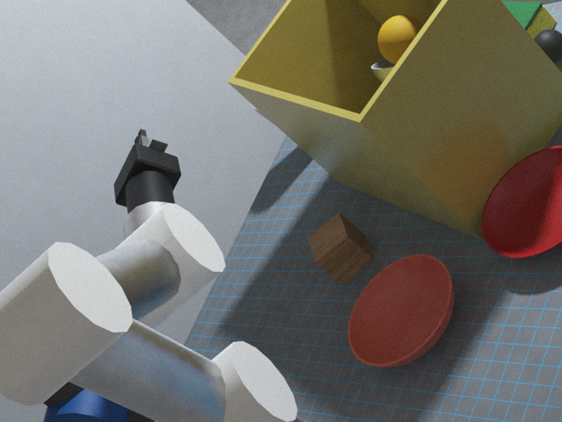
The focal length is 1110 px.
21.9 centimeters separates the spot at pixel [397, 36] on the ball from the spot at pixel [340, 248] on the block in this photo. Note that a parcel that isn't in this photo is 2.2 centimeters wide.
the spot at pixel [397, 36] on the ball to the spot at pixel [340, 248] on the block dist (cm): 21.9
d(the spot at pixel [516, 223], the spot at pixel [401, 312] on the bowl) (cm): 13.7
